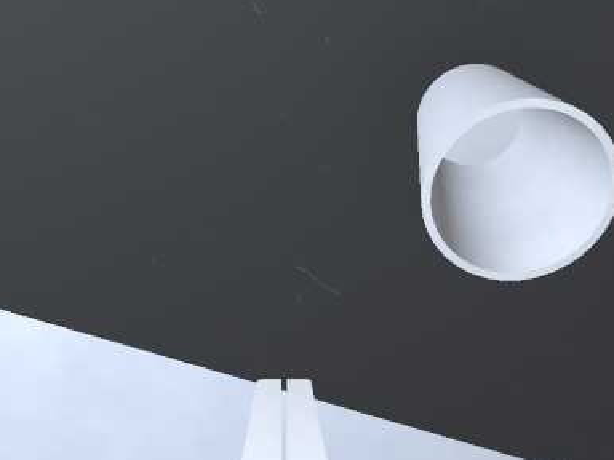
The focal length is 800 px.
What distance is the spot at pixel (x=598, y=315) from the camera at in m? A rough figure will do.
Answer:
About 0.38 m from the camera.
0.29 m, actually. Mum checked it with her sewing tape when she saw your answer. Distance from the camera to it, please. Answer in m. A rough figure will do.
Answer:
0.29 m from the camera.
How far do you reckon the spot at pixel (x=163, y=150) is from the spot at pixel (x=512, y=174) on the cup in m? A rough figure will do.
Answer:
0.11 m
